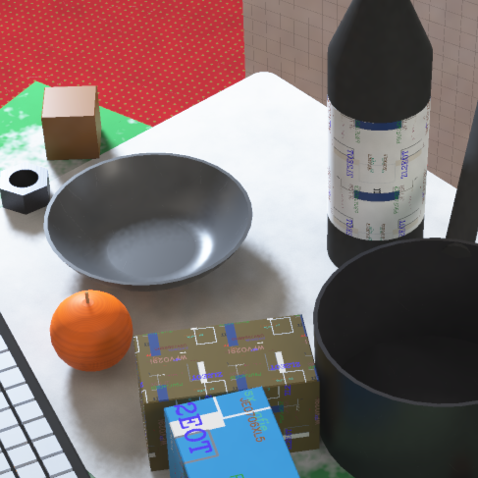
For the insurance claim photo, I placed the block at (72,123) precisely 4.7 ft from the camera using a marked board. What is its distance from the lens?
4.7 ft
